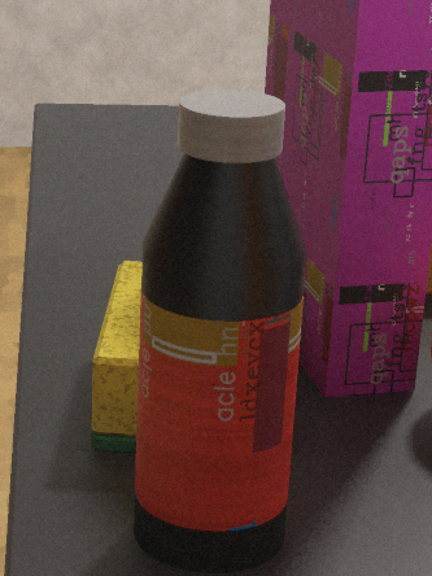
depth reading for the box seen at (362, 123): 21.4 inches
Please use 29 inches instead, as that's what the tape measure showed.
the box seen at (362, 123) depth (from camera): 29 inches
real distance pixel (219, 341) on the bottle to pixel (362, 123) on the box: 7.5 inches
